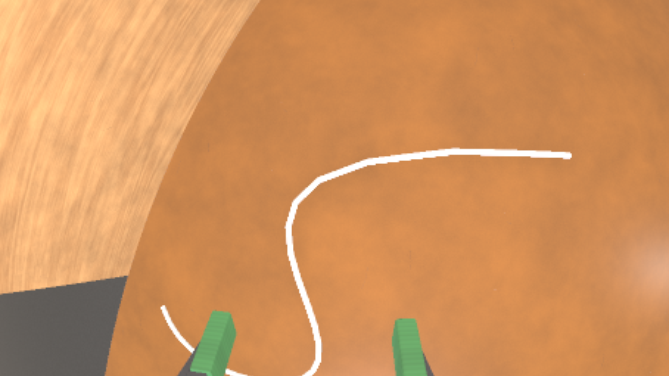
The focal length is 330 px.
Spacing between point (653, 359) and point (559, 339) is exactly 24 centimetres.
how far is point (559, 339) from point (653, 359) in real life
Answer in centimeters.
24 centimetres
